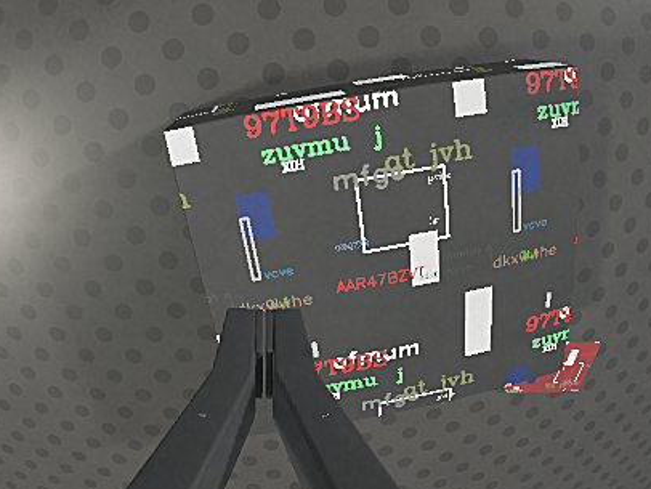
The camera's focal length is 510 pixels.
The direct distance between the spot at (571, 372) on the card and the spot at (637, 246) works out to 5in.
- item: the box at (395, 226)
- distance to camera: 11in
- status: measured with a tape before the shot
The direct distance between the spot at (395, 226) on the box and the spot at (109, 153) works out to 7.5in.
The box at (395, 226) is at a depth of 11in.
